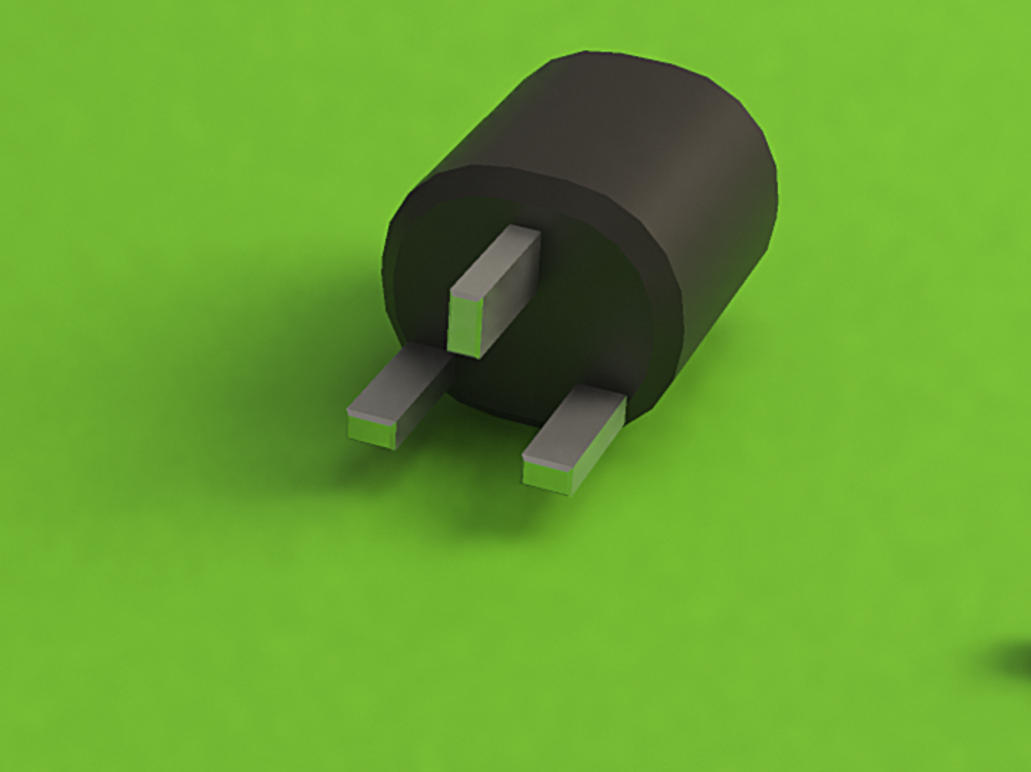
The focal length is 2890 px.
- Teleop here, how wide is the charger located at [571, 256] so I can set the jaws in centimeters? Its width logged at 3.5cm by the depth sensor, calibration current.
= 3.5
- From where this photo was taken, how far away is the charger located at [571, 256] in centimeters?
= 30.9
